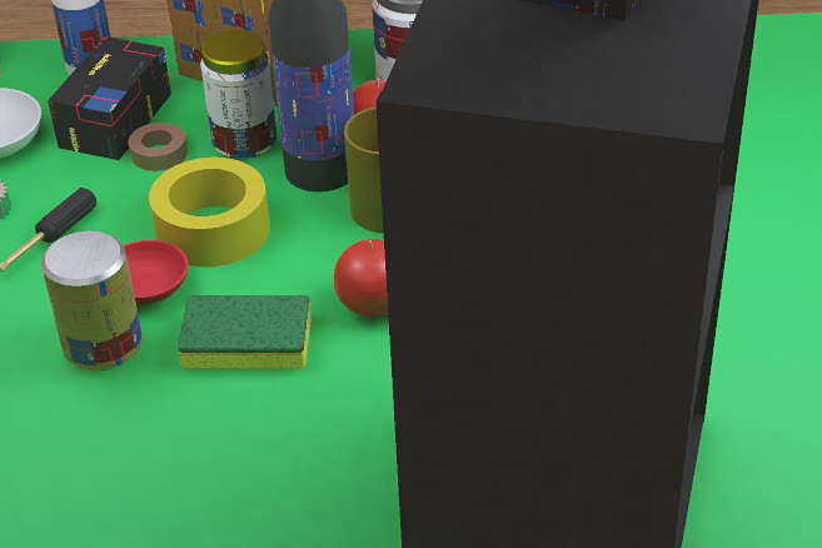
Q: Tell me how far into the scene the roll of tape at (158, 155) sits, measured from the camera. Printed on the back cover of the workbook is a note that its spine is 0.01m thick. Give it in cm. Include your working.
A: Real size: about 5.7 cm
Opposite edges: (131, 152), (185, 141)
Size in the image = sqrt((185 - 131)^2 + (152 - 141)^2) = 55 px
Focal length: about 1670 px
Distance from the camera = focal length * real size / size in the image = 1670 * 5.7 / 55 = 173.1 cm
